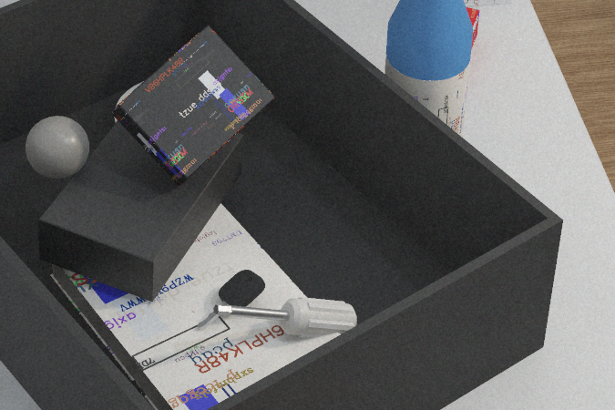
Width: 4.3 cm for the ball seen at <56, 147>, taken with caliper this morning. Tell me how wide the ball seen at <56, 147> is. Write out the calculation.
Actual span = 4.3 cm (from the question)
There's nothing to calculate: the width is 4.3 cm.
